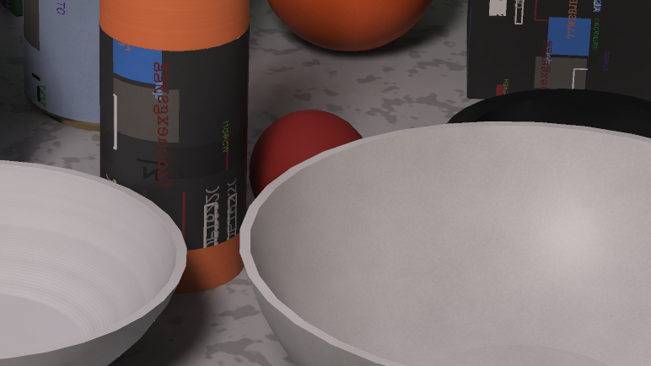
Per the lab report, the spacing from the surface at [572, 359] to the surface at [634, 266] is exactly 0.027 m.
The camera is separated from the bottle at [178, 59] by 0.623 m.
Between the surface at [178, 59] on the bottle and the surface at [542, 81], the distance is 0.15 m.
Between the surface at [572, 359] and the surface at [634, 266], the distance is 0.027 m.
